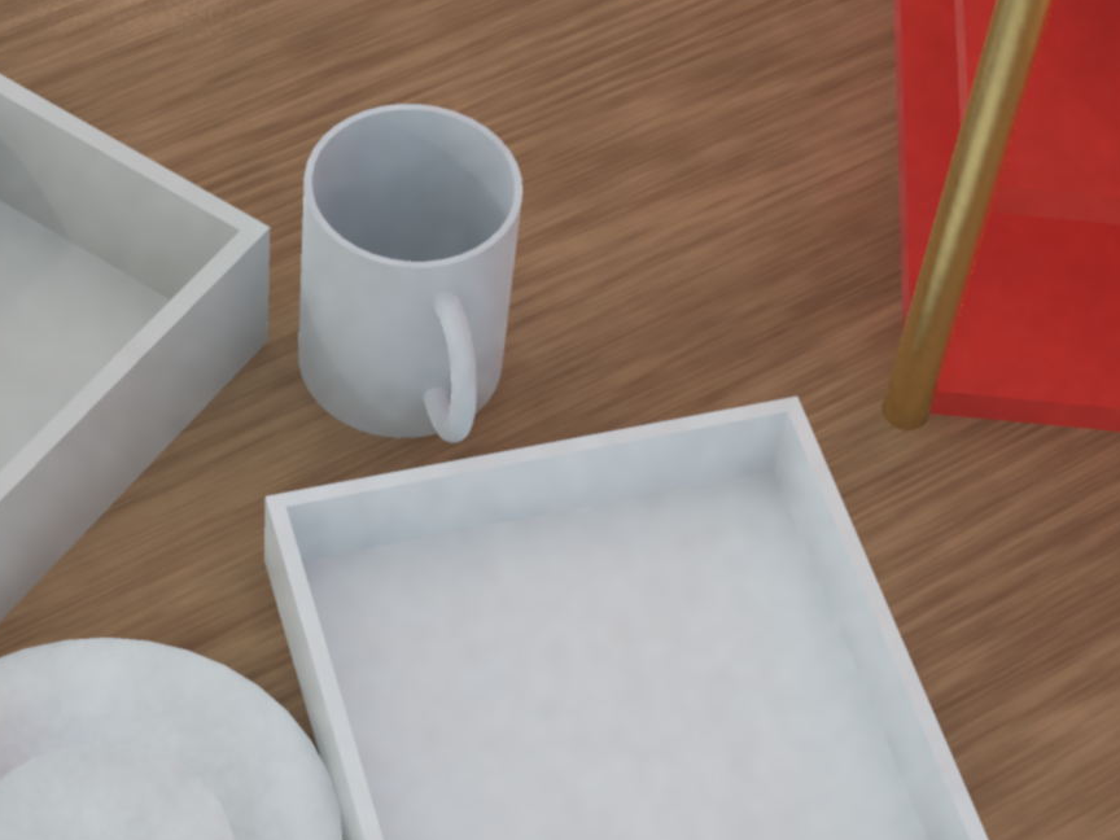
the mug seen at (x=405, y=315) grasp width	8 centimeters
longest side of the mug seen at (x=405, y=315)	14 centimeters
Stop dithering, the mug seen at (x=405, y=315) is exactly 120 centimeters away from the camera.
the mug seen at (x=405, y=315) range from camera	120 centimeters
